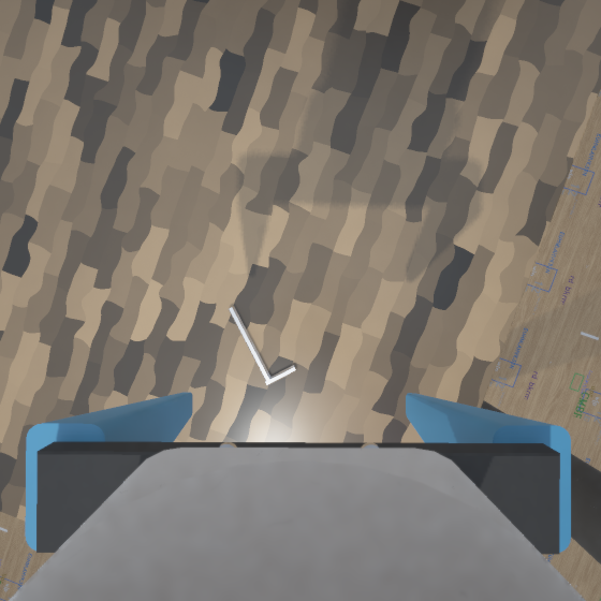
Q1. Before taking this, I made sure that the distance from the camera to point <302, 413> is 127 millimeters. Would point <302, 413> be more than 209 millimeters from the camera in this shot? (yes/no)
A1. No

